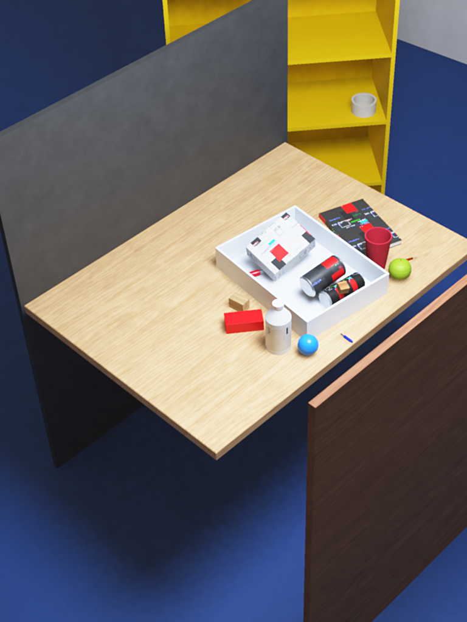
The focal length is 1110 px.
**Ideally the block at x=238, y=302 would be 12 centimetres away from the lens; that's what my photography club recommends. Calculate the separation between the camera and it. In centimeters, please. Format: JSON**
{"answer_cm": 306}

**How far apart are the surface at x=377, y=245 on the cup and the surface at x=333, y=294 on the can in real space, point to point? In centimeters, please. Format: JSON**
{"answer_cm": 20}

